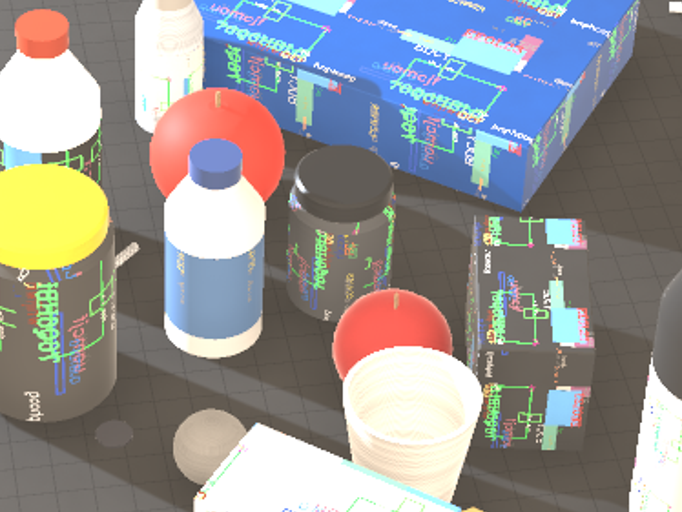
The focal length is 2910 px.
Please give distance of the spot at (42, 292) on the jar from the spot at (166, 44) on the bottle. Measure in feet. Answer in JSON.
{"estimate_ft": 0.9}
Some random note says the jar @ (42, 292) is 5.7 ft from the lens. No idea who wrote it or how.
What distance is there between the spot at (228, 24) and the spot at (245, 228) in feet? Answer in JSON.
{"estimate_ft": 0.8}
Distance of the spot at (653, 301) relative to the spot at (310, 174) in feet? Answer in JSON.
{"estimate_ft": 0.8}
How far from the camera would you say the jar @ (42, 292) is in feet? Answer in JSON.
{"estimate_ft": 5.2}
